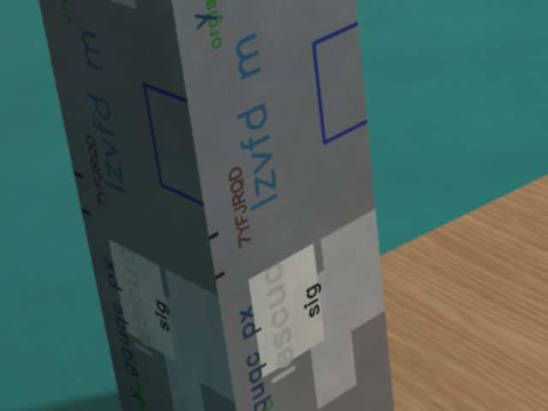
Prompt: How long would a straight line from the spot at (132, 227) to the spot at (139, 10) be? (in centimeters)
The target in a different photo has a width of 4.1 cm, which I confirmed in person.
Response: 8.5 cm

